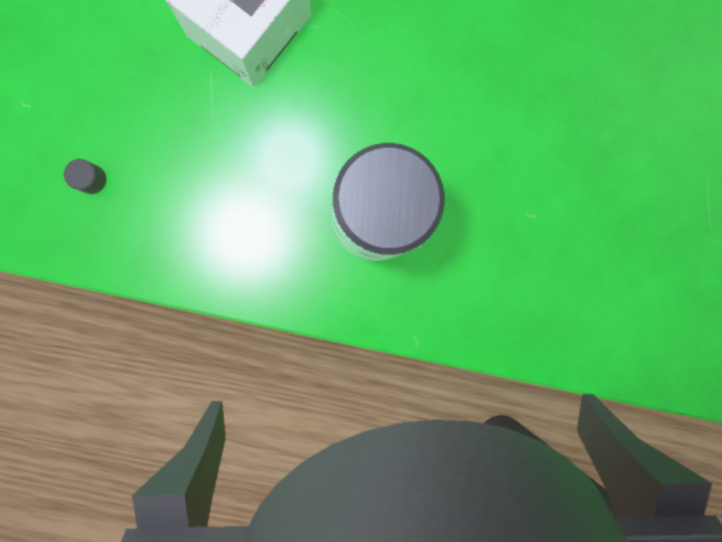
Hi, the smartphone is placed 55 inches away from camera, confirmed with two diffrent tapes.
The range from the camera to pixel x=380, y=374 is 46.5 inches.
